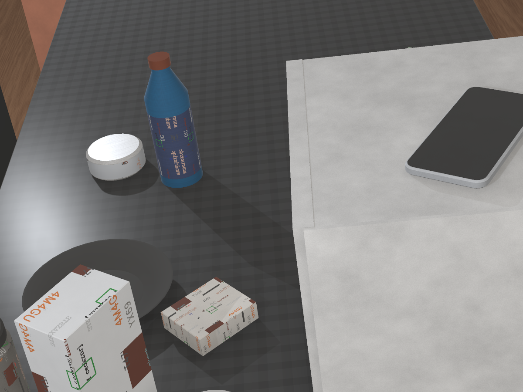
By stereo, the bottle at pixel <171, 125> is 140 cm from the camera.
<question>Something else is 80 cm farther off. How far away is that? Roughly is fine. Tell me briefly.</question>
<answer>That comes to 220 cm.</answer>
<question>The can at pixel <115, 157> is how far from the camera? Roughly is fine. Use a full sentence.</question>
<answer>The can at pixel <115, 157> is at a depth of 148 cm.</answer>
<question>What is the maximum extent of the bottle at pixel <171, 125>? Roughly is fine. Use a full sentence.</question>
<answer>The true length of the bottle at pixel <171, 125>, not its pixel size, is 21 cm.</answer>
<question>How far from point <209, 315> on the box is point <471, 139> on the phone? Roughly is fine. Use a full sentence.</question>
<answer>A straight line from point <471, 139> on the phone to point <209, 315> on the box would be 43 cm long.</answer>
